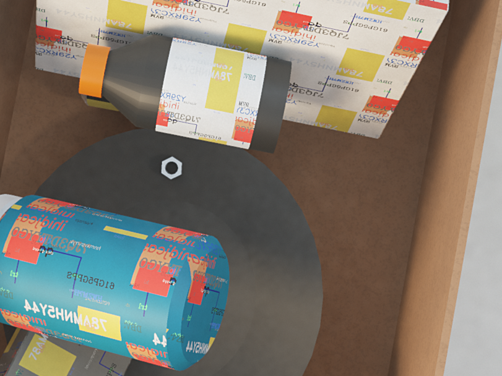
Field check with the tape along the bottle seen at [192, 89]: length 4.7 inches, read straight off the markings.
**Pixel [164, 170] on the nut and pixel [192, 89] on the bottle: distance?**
5 inches.

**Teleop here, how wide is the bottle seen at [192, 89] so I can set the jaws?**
2.1 inches.

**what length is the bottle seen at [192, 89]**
4.7 inches.

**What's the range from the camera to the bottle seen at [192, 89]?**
30.1 inches.

